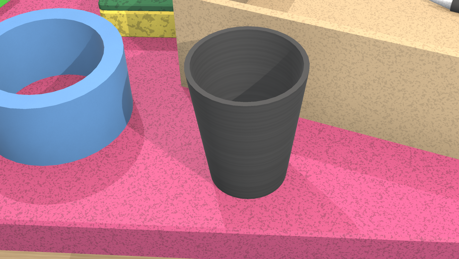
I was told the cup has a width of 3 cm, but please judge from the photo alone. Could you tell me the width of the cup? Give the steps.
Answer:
Distance from the camera ≈ 37.0 cm
Opposite edges: (198, 124), (303, 97)
Size in the image = √((303 - 198)² + (124 - 97)²) = 108 px
Focal length ≈ 700 px
True size = distance from the camera × size in the image / focal length = 37.0 × 108 / 700 = 5.7 cm
